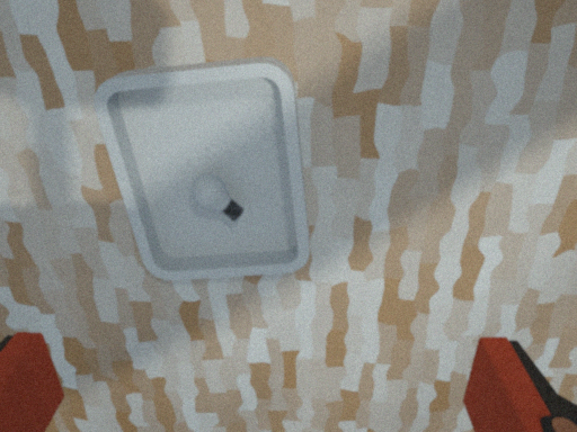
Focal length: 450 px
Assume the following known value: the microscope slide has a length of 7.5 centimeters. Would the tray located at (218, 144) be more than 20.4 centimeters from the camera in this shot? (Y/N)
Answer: Y
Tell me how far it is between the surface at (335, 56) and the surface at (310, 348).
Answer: About 23.8 centimeters.
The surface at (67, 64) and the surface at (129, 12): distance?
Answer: My estimate is 5.3 centimeters.
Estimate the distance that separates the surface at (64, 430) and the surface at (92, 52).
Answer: Just about 37.8 centimeters.
